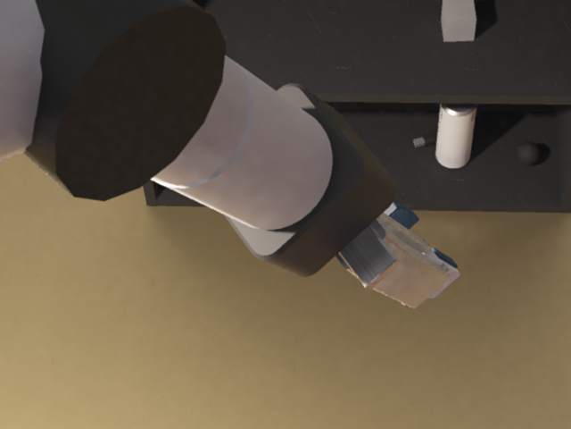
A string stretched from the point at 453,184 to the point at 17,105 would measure 168 cm.
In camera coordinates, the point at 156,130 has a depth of 37.1 cm.
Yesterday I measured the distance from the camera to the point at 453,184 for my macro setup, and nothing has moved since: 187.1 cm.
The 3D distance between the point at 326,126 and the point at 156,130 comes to 12.6 cm.
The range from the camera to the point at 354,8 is 175.3 cm.
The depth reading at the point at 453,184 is 187.1 cm.
